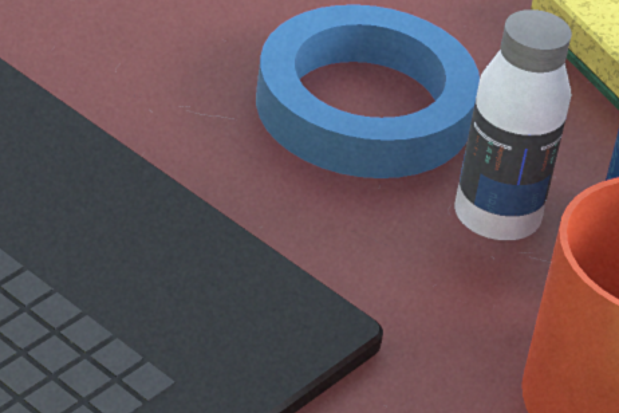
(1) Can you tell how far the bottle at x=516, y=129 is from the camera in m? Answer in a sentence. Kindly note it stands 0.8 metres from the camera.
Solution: The depth of the bottle at x=516, y=129 is 0.8 metres.
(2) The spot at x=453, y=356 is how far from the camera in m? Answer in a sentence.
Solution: Measured from the camera, the spot at x=453, y=356 is 0.784 metres away.
